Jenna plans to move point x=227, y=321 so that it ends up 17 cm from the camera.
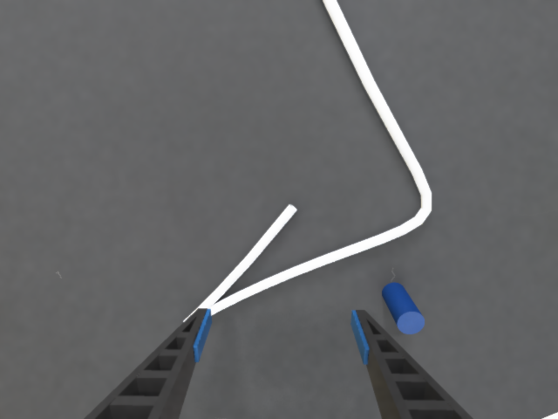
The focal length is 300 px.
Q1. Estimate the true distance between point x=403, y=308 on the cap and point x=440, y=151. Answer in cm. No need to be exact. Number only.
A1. 9

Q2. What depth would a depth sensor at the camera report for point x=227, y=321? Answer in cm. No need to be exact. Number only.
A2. 20

